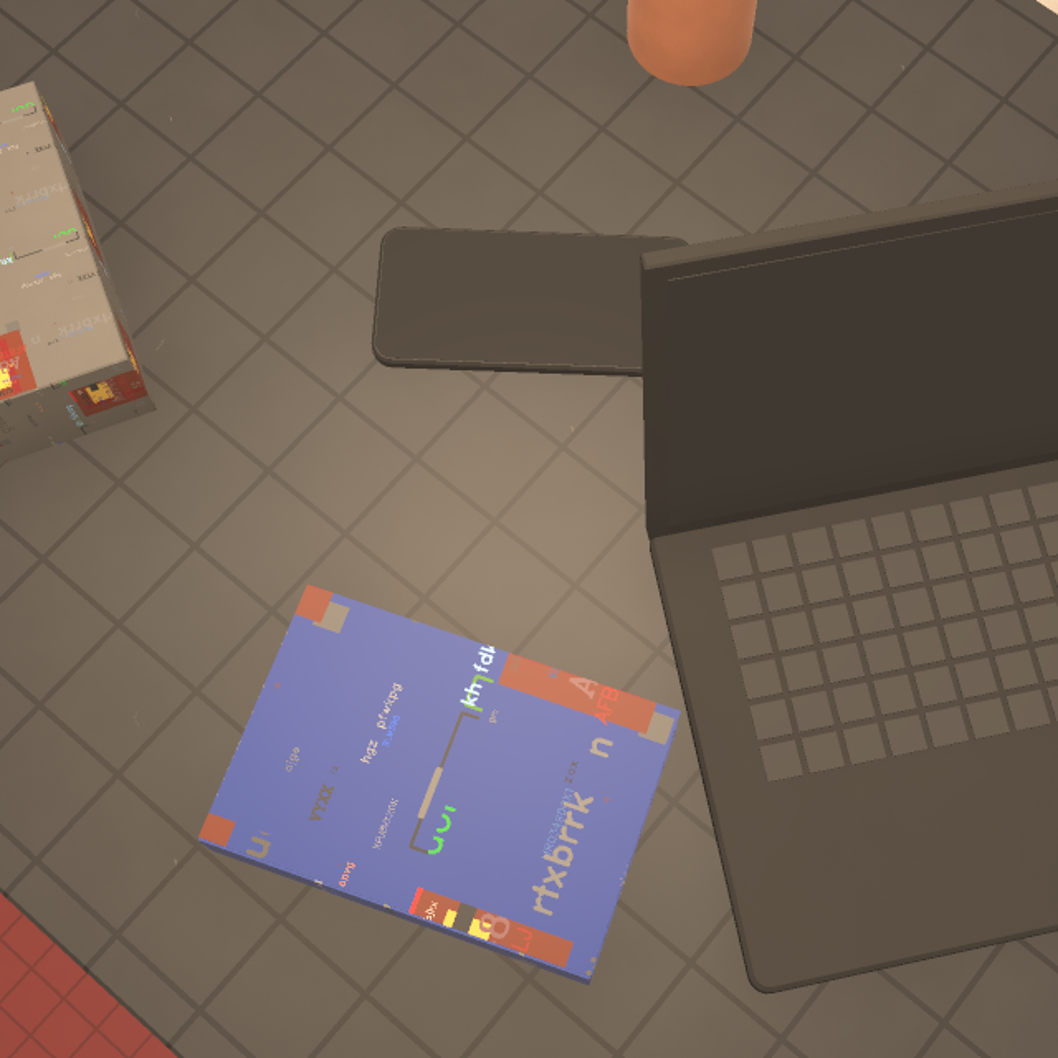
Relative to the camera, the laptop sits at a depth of 31.3 inches.
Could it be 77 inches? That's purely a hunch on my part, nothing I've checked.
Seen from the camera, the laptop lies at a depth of 31.3 inches.
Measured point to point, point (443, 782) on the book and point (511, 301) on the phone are 9.6 inches apart.
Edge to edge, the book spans 4.8 inches.
